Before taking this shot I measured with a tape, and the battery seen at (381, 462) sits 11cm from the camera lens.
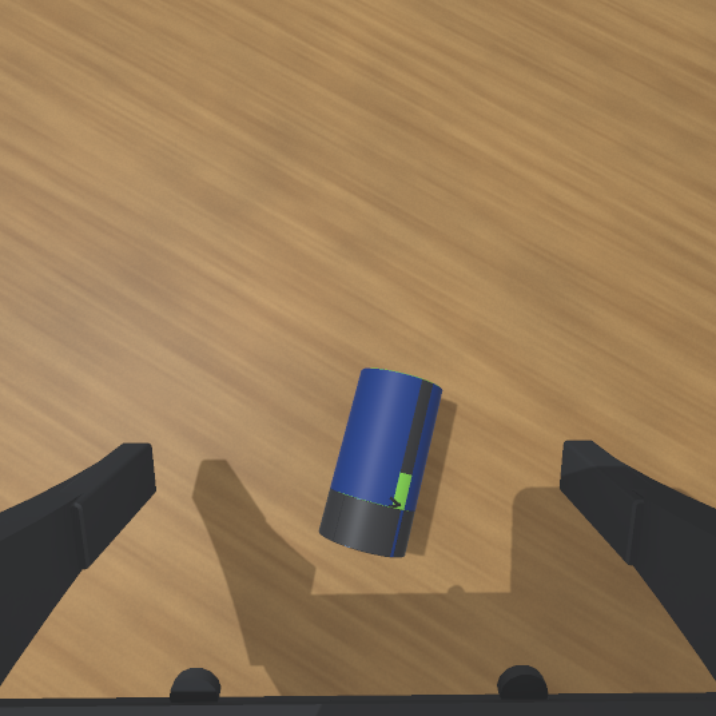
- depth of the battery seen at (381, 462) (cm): 11
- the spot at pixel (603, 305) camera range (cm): 14
